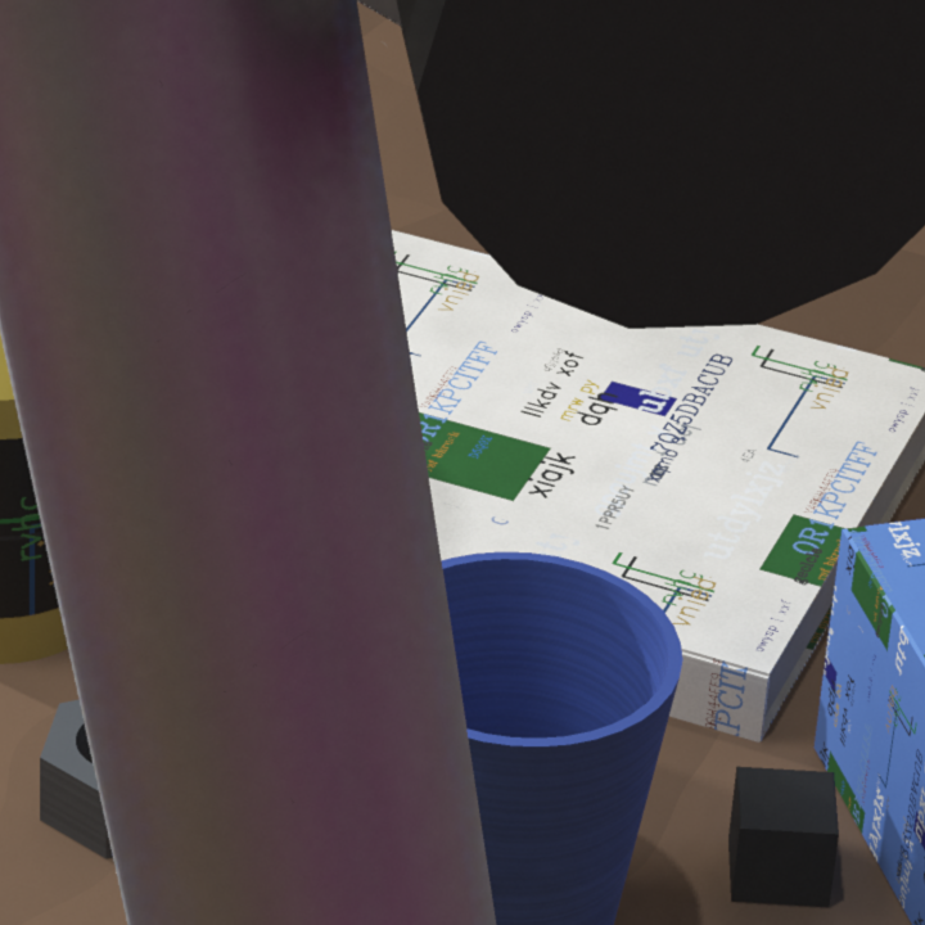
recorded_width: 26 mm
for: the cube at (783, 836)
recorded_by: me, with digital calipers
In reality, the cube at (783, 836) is 26 mm wide.
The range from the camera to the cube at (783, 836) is 1067 mm.
